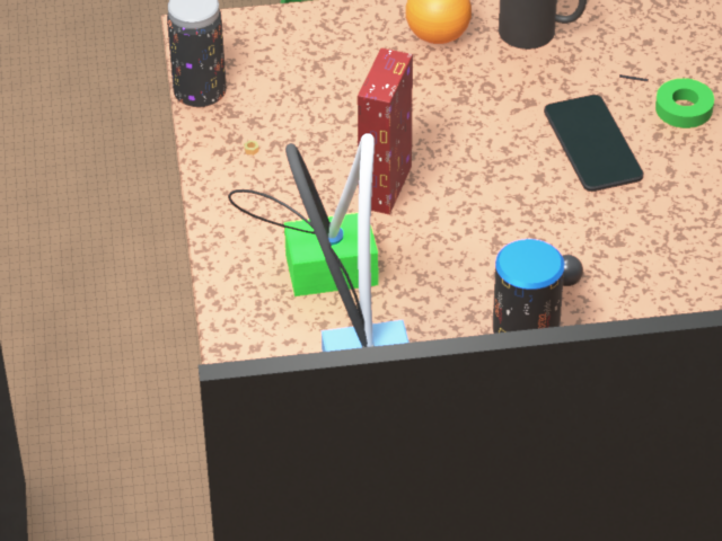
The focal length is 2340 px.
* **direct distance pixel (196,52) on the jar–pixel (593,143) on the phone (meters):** 0.48
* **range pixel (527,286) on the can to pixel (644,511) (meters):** 0.28
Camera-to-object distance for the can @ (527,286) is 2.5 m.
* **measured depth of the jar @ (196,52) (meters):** 2.79
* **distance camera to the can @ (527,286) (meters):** 2.5
